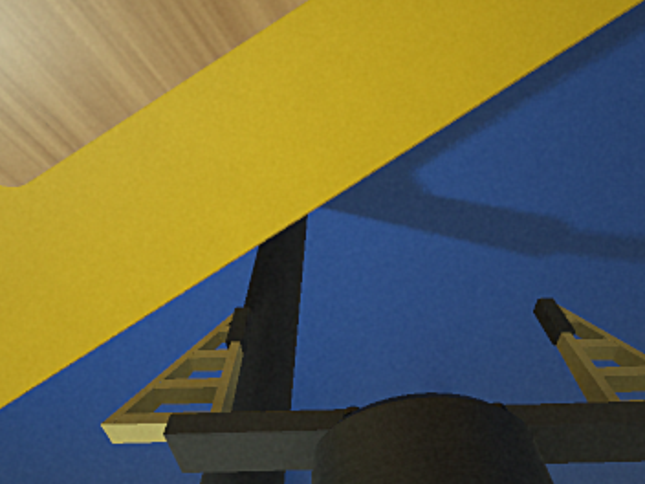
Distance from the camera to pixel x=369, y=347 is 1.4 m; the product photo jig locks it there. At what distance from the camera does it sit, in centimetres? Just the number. 140
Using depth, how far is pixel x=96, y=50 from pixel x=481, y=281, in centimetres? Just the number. 121
